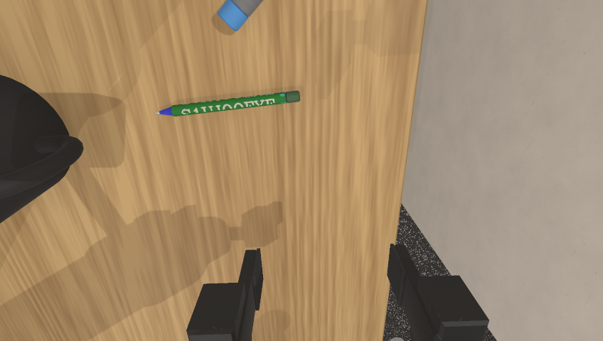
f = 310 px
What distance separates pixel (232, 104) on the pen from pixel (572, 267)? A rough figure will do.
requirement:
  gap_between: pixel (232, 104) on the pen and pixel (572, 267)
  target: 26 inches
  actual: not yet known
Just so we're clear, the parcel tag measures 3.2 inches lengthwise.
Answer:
22 inches
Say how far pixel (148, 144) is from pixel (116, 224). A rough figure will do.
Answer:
3 inches
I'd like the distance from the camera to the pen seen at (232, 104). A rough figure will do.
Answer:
8 inches
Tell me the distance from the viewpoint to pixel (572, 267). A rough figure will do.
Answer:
18 inches
